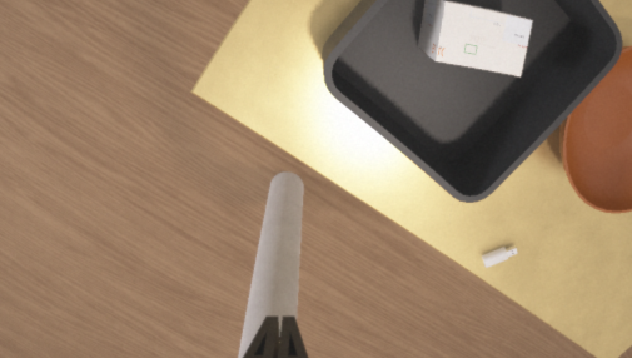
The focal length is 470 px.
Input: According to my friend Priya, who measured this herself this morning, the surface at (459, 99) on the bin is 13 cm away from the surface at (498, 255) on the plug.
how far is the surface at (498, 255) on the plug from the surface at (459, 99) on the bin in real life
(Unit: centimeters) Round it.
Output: 13 cm
